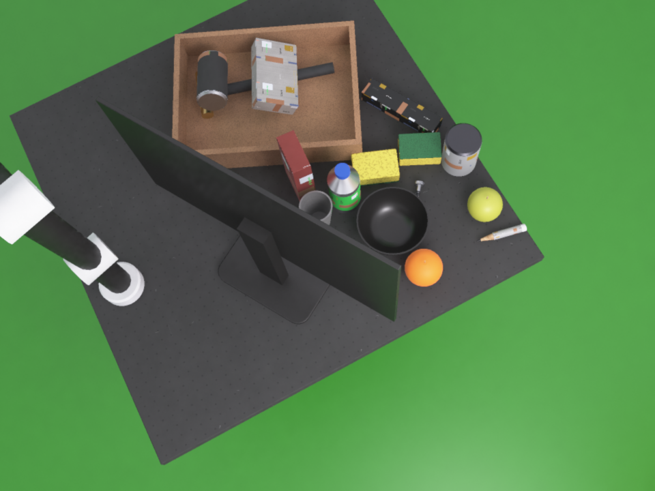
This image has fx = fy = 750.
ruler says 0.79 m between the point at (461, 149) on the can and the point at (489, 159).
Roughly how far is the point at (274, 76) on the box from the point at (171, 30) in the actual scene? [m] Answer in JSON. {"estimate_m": 0.97}
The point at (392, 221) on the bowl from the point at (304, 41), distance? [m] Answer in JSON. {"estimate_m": 0.39}
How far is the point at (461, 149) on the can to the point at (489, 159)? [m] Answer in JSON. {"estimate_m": 0.79}
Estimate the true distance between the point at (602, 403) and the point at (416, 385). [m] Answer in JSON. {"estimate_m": 0.44}
